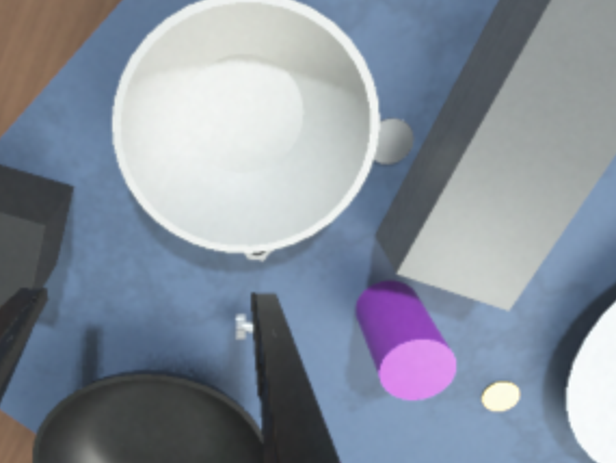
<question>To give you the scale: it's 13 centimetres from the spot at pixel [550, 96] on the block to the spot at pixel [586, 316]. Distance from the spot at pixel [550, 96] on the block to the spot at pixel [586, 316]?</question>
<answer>13 centimetres</answer>
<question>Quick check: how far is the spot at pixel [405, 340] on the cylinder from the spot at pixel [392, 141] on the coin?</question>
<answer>About 7.8 centimetres</answer>
